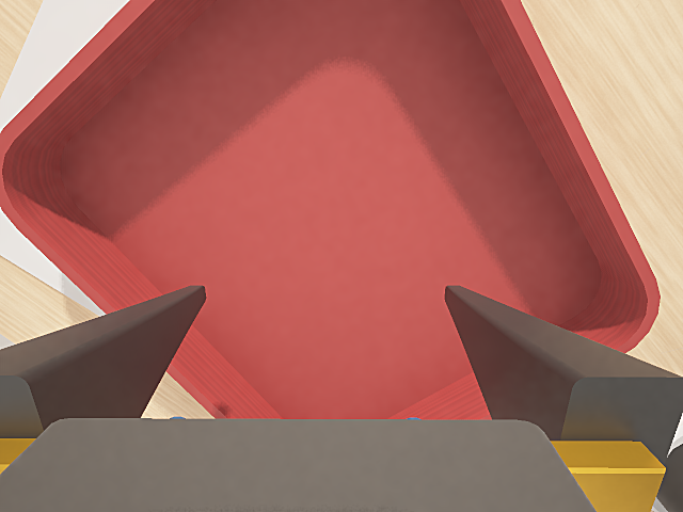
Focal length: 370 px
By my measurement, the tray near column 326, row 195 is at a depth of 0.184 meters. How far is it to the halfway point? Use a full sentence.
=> That would be 0.092 meters.
